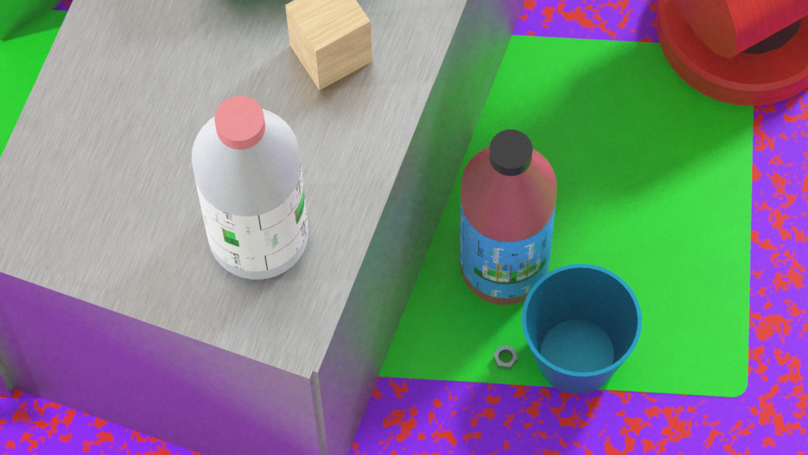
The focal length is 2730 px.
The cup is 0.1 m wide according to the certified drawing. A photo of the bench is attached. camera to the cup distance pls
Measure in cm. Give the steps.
True size ≈ 10.0 cm (as stated)
Edge pixels: (530, 350), (637, 301)
Size in the image = sqrt((637 - 530)^2 + (350 - 301)^2) = 118 px
Distance from the camera = focal length * true size / size in the image = 2730 * 10.0 / 118 = 231.4 cm
